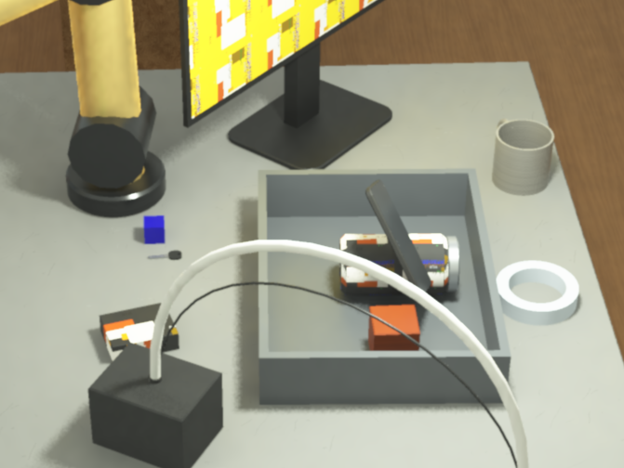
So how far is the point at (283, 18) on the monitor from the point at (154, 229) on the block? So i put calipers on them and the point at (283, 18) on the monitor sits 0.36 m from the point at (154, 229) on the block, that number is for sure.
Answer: 0.36 m
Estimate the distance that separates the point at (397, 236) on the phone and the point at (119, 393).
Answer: 0.43 m
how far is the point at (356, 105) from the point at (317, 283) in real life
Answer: It comes to 0.45 m.
